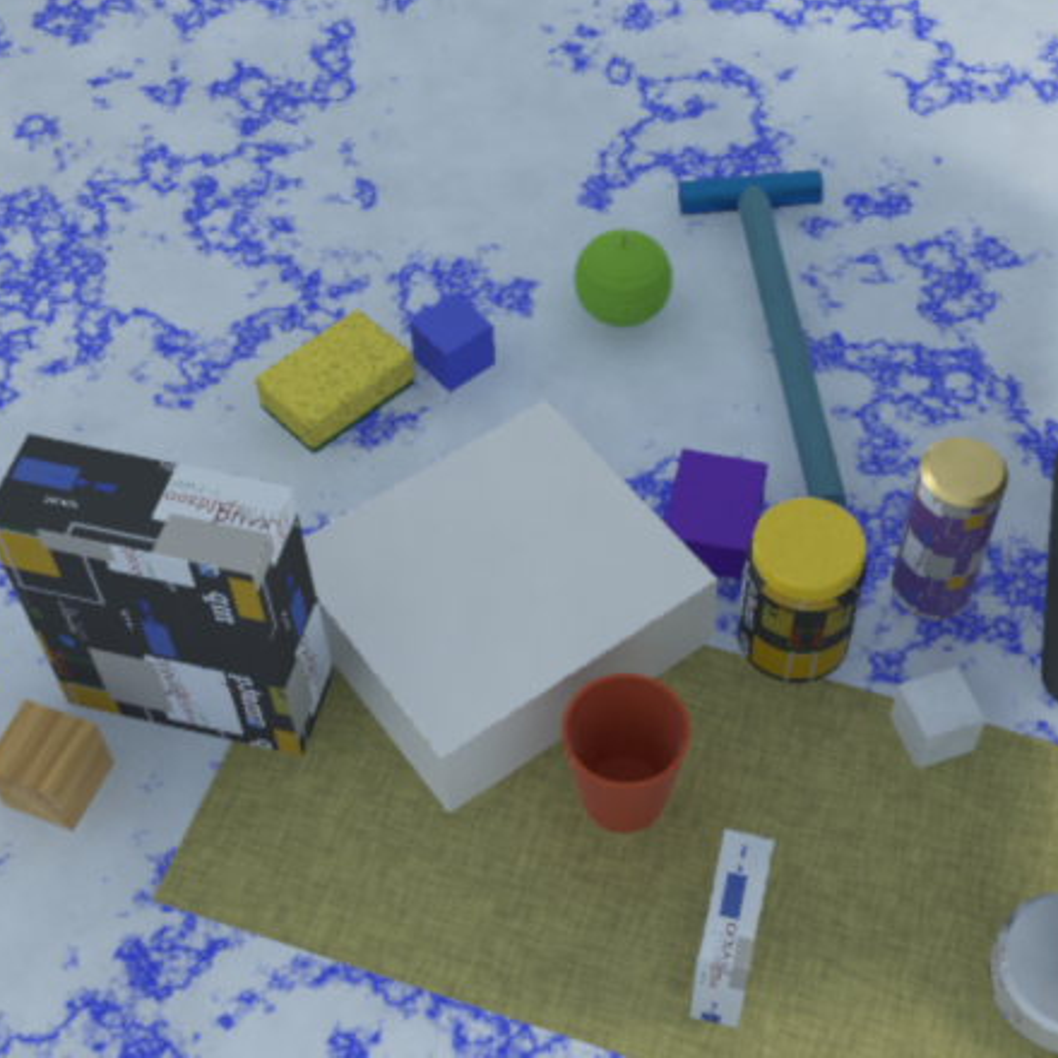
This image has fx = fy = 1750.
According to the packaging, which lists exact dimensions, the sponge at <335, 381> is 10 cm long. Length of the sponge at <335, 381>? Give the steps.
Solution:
Physical size = 10.0 cm (from the question)
So the length is 10.0 cm.
